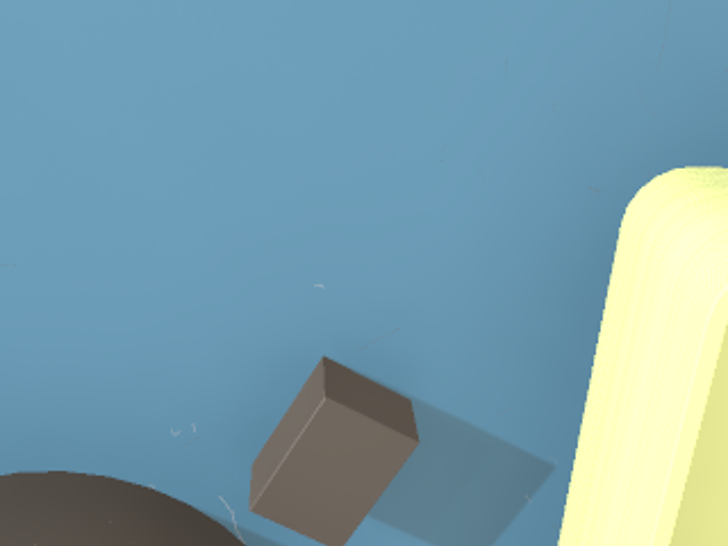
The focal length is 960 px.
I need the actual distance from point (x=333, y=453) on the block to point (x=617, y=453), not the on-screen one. About 5.8 cm.
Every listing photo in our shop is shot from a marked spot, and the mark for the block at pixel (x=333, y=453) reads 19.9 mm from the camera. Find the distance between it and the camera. I think there's been a mix-up: it looks like 19.9 cm, not 19.9 mm.
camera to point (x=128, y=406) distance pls About 21.2 cm.
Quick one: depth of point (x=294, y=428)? About 20.2 cm.
